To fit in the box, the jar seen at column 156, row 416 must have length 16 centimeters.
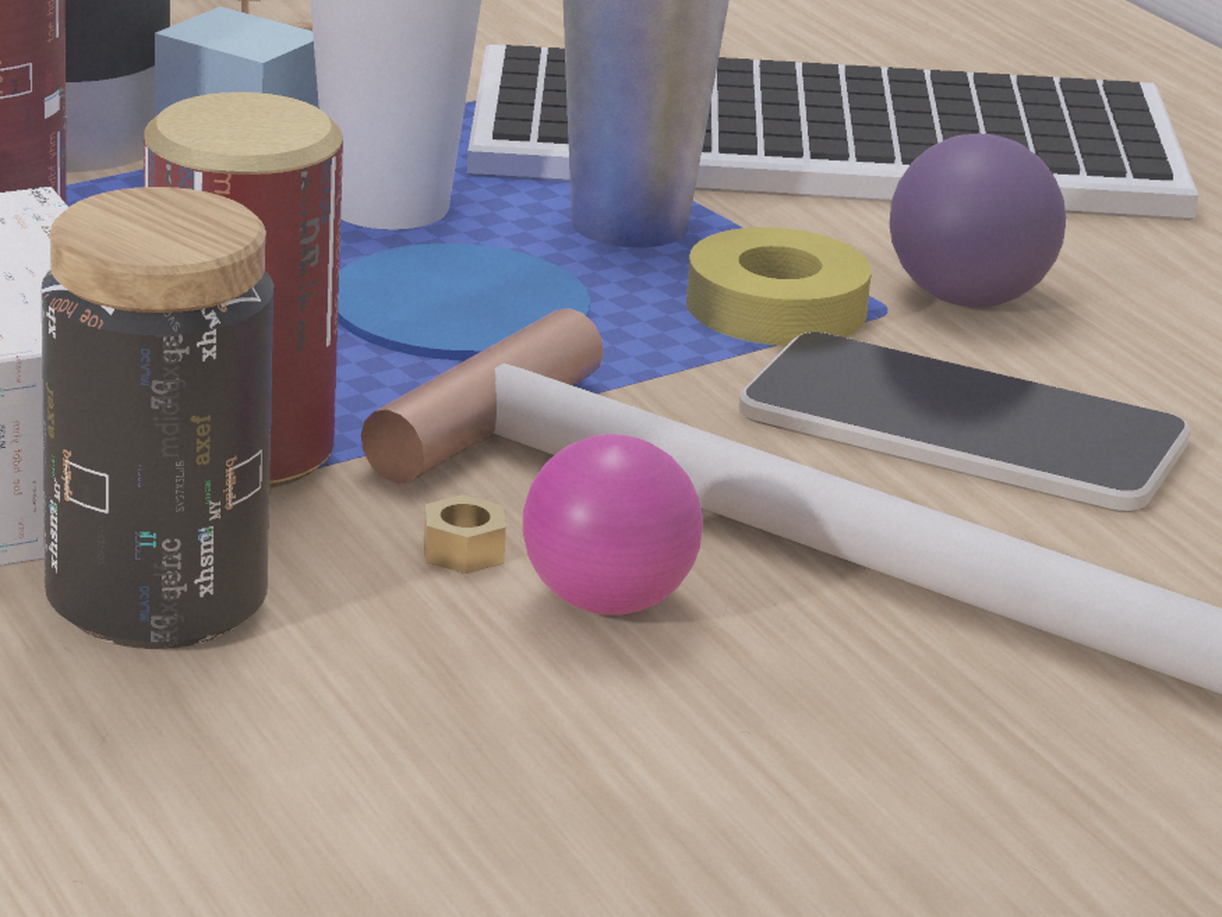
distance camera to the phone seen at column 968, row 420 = 113.6 centimeters
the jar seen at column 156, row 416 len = 14.1 centimeters
